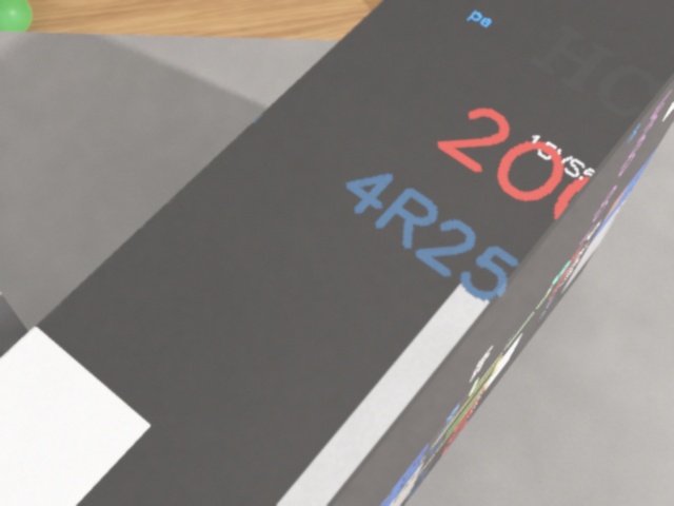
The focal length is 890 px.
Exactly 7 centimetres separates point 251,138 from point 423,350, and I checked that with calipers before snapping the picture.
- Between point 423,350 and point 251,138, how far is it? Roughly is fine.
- 7 centimetres
